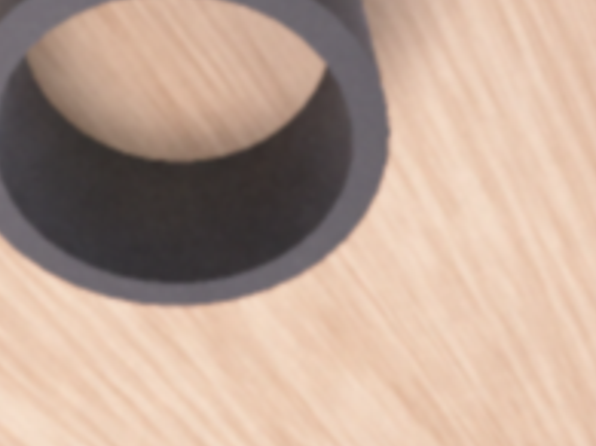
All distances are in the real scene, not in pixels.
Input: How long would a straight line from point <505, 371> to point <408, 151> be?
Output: Around 4 inches
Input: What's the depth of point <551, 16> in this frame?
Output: Around 10.2 inches
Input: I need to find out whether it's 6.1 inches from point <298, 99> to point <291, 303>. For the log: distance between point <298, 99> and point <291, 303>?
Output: Around 3 inches
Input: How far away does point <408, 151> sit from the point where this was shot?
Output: Around 11.1 inches
